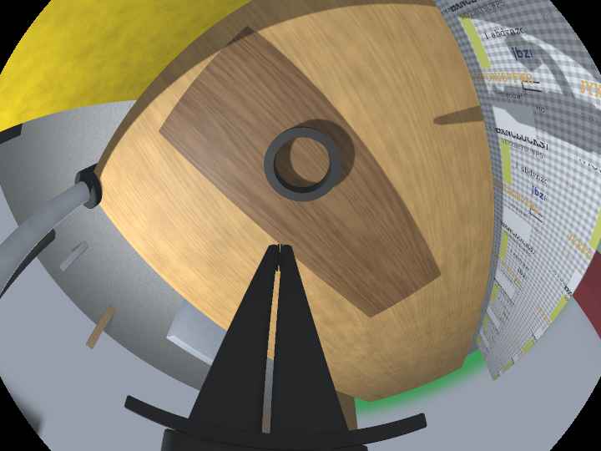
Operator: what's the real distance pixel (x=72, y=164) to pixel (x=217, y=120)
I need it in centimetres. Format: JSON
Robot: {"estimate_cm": 170}
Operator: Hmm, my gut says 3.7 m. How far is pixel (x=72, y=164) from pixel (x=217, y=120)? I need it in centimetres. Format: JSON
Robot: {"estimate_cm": 170}
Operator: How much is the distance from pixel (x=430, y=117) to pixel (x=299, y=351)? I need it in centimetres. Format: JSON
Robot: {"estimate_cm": 33.4}
